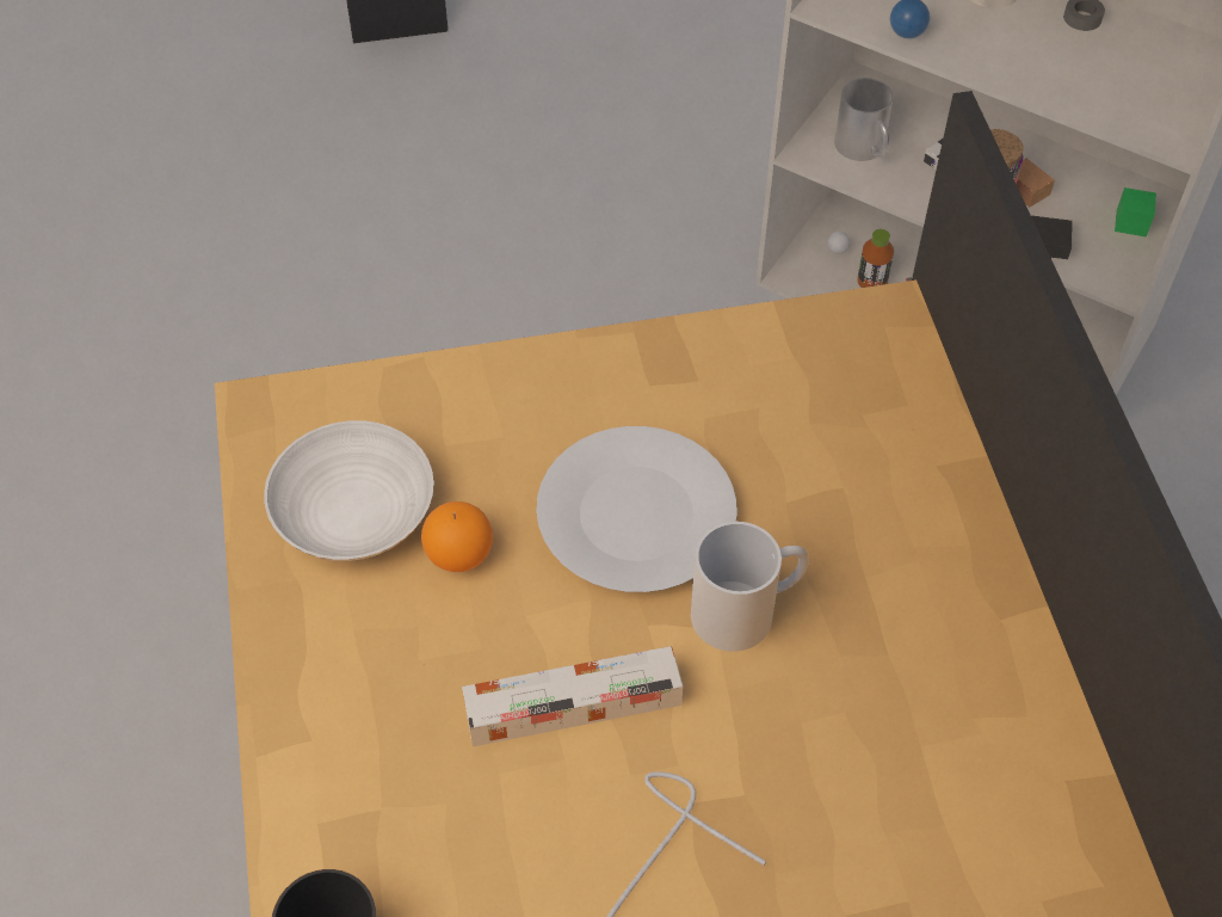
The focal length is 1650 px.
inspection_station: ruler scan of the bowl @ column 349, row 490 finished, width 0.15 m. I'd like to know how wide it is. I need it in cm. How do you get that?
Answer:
Physical size = 15.0 cm, as given
No estimate is needed, so the answer is 15.0 cm.
